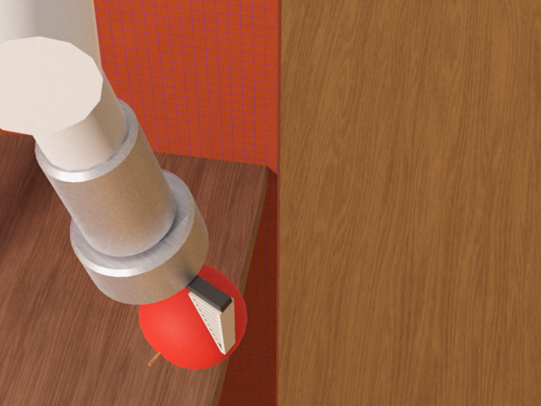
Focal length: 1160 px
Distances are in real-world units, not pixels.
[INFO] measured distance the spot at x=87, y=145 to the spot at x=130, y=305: 648mm
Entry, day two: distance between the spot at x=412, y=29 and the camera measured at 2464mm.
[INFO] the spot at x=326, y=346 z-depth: 1954mm
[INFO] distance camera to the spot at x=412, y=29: 2464mm
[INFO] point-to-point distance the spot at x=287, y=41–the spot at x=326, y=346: 761mm
